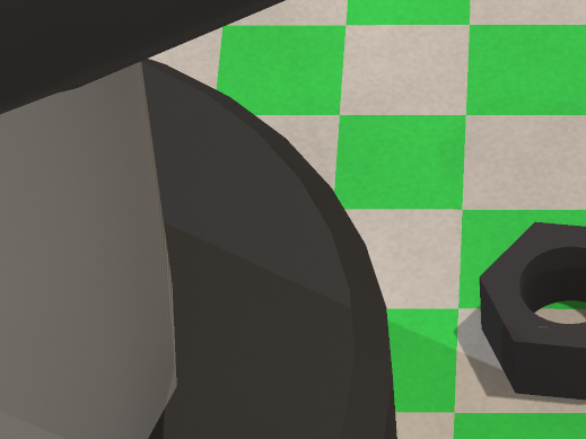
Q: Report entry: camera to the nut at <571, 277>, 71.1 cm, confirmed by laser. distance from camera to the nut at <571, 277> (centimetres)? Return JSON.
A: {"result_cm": 71.1}
